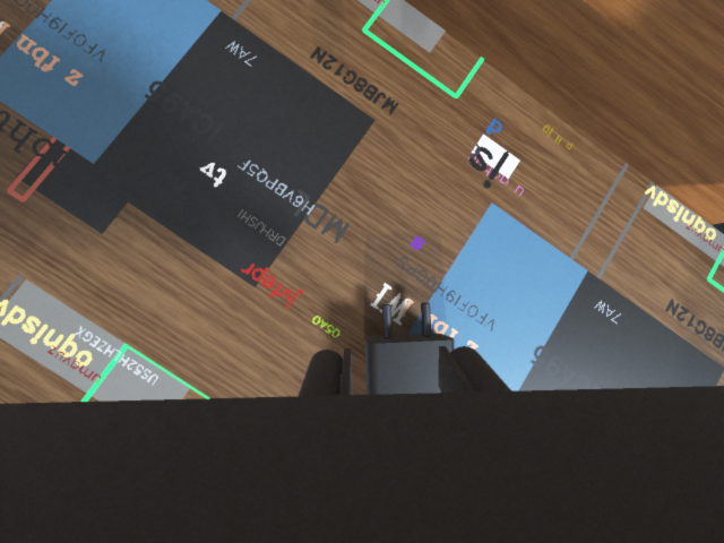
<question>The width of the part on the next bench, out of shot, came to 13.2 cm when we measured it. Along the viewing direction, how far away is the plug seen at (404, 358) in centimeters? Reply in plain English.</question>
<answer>It's about 13.9 cm away.</answer>
